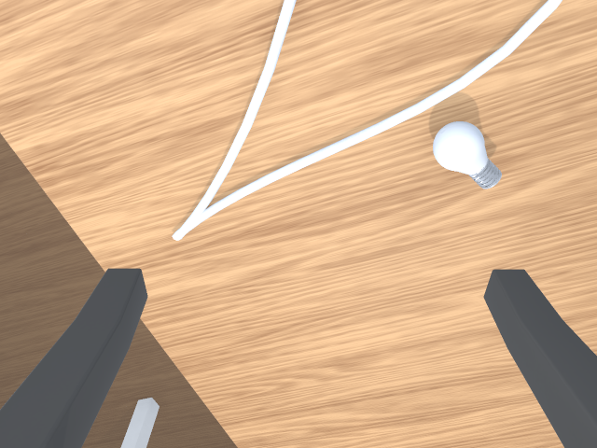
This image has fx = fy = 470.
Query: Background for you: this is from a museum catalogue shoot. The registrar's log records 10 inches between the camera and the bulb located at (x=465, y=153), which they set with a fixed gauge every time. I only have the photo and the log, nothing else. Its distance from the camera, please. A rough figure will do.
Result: 10 inches
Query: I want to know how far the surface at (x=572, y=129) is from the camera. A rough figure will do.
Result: around 11 inches
